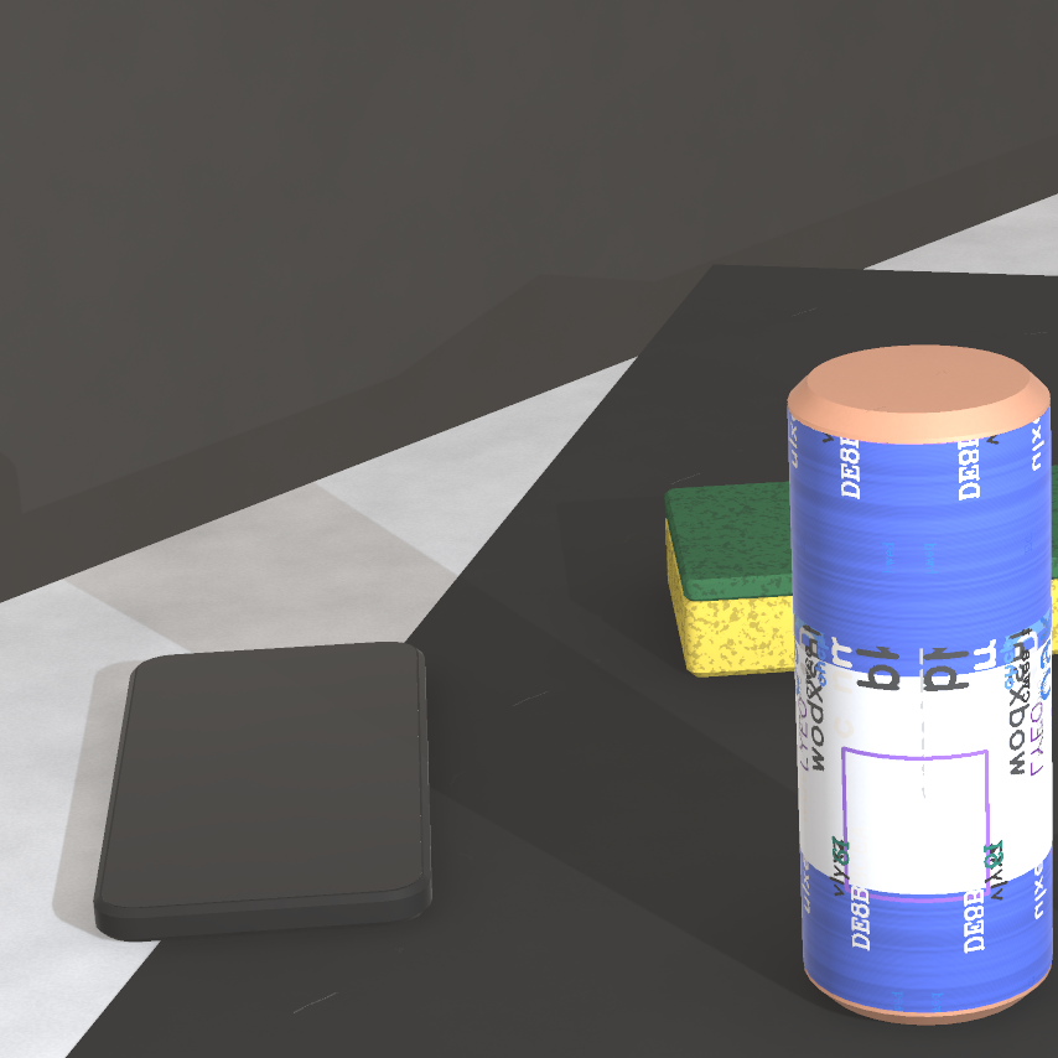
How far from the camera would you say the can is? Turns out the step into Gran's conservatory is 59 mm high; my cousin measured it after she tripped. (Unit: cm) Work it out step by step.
Physical span ≈ 14.0 cm
Edges: (918, 345), (925, 1023)
Apparent span = √((925 − 918)² + (1023 − 345)²) = 678 px
Focal length ≈ 3820 px
Depth = focal length × physical span / apparent span = 3820 × 14.0 / 678 = 78.9 cm
